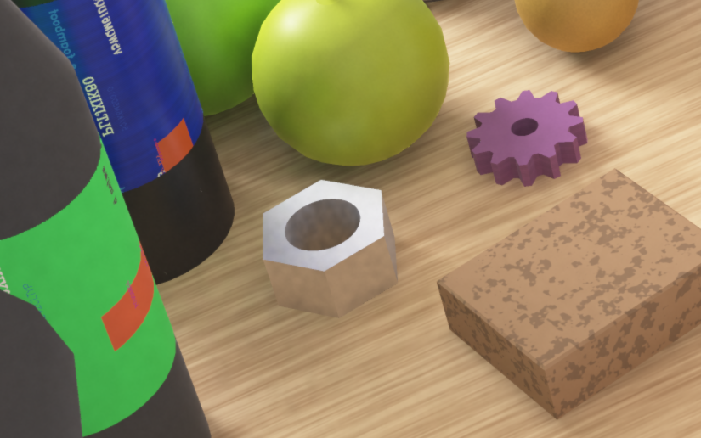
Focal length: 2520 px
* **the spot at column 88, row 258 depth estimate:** 68.2 cm
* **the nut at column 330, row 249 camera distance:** 78.1 cm
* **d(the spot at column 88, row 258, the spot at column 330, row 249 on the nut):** 11.7 cm
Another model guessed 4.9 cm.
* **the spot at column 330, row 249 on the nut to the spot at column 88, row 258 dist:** 11.7 cm
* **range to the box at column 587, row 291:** 73.7 cm
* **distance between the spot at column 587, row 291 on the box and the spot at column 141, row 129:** 15 cm
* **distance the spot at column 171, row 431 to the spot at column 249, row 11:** 17.4 cm
